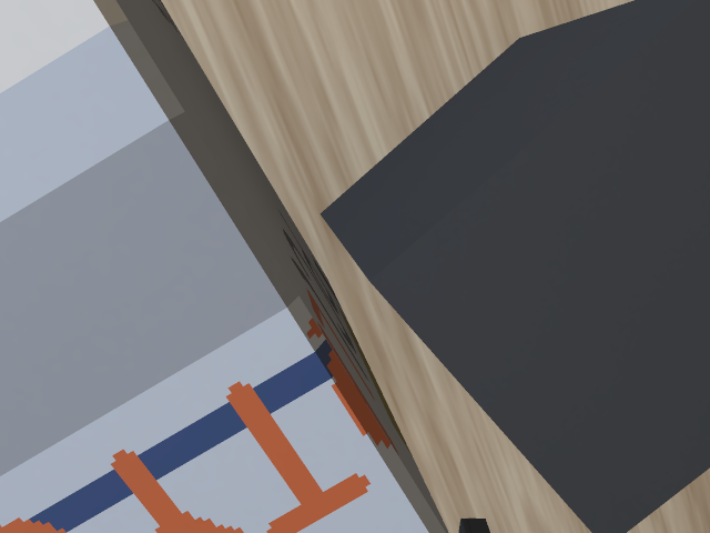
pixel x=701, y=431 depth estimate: 2.6 inches
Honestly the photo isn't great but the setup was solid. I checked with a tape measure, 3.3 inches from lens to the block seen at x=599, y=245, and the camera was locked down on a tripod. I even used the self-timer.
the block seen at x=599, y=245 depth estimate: 3.3 inches
